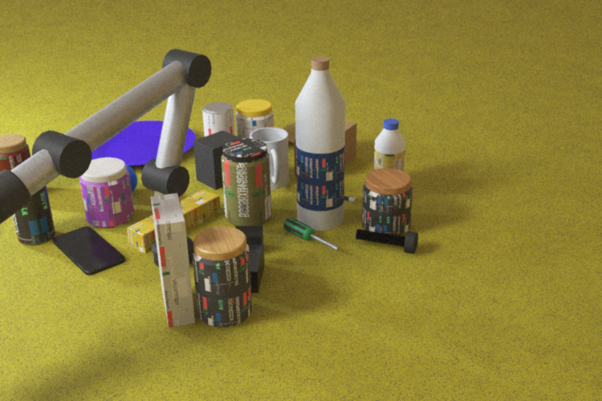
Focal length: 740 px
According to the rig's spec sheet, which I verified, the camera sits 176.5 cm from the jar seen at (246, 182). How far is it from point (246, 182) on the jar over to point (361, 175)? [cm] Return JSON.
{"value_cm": 43.7}
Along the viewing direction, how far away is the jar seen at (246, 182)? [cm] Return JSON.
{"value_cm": 176.5}
